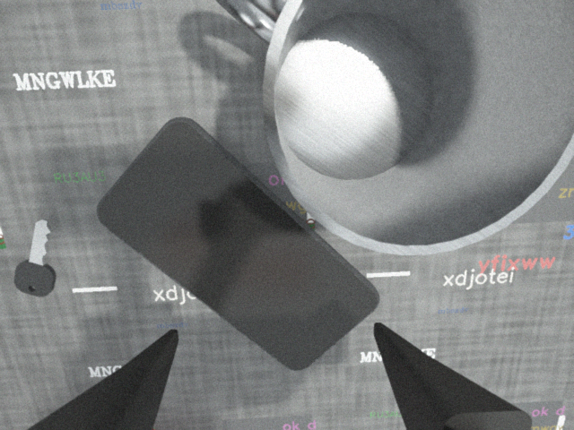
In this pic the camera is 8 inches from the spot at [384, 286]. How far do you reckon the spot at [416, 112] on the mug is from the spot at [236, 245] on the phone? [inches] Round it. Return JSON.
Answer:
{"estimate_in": 4}
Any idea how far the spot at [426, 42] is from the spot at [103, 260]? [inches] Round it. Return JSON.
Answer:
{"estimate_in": 8}
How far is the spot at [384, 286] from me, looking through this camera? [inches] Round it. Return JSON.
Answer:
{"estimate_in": 8}
